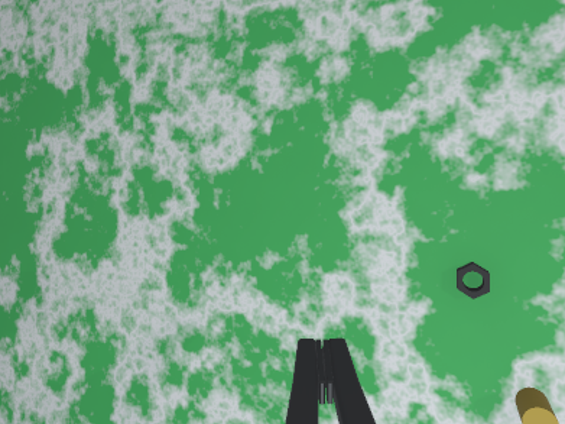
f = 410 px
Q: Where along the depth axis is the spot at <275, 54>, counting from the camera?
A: 0.32 m
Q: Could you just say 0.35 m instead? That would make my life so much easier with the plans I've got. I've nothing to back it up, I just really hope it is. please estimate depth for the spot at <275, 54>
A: 0.32 m
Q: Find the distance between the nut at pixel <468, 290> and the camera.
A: 0.27 m
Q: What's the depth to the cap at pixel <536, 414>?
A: 0.24 m
